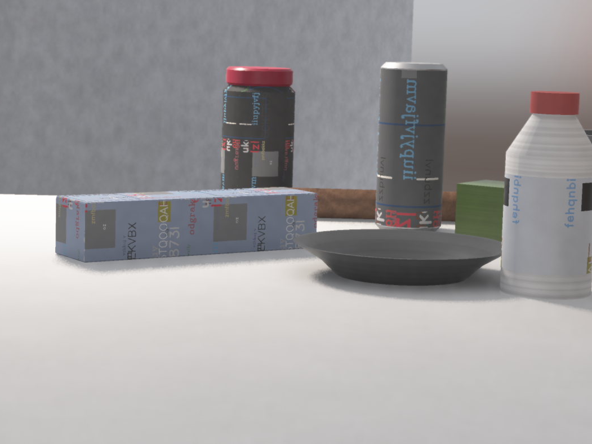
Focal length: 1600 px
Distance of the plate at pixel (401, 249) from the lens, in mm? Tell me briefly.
Somewhere near 1107 mm.
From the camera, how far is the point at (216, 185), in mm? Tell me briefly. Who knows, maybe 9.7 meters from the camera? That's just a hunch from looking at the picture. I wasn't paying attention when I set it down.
That's 5520 mm.
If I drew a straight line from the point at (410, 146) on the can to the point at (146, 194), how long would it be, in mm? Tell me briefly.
They're about 241 mm apart.
